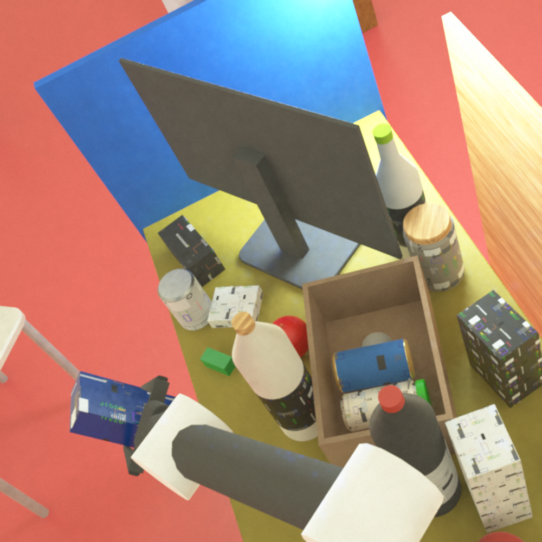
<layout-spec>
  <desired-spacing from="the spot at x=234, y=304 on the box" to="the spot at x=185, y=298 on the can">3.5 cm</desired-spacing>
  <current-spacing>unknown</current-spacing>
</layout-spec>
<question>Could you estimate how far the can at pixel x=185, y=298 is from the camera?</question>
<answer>About 147.8 cm.</answer>
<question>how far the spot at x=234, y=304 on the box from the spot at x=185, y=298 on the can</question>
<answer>About 10.1 cm.</answer>
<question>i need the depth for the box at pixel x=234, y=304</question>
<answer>About 152.9 cm.</answer>
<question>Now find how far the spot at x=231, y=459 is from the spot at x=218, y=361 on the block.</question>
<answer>About 65.7 cm.</answer>
